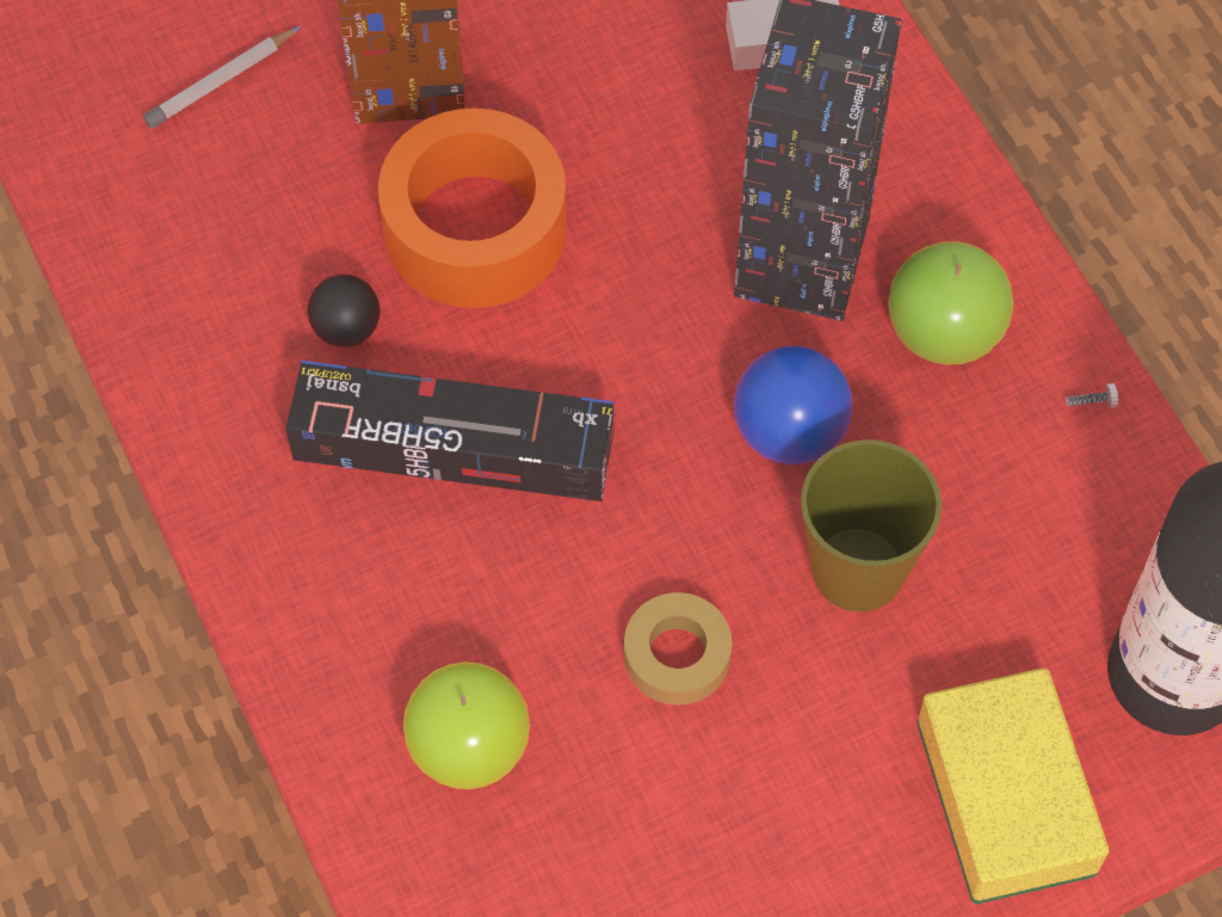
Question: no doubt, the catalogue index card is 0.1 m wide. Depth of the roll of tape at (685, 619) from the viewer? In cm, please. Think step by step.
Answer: True size ≈ 5.9 cm
Edges: (624, 648), (730, 648)
Size in pixels = 730 - 624 = 106 px
Focal length ≈ 2650 px
Depth = focal length × true size / size in pixels = 2650 × 5.9 / 106 = 147.5 cm
